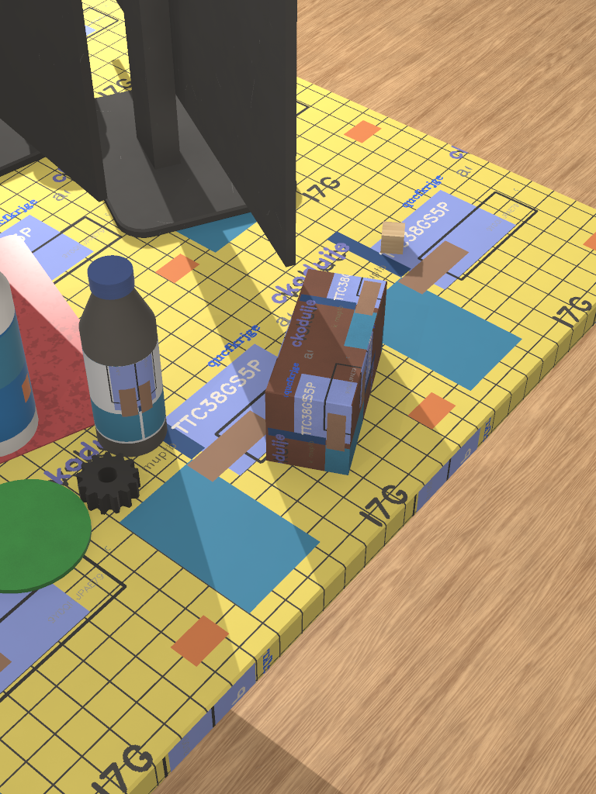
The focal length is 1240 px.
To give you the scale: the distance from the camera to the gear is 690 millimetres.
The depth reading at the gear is 690 millimetres.
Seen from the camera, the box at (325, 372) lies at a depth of 688 millimetres.
